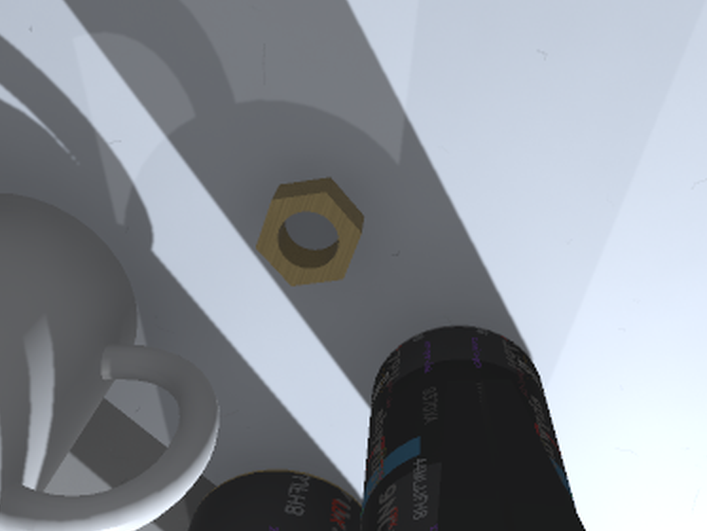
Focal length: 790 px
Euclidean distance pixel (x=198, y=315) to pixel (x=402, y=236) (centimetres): 7
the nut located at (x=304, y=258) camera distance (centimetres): 23
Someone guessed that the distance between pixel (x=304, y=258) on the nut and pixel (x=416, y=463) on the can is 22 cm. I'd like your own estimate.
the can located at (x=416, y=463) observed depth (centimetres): 18
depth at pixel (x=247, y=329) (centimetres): 24
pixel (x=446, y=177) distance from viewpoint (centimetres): 22
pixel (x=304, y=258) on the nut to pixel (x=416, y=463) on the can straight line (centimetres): 7
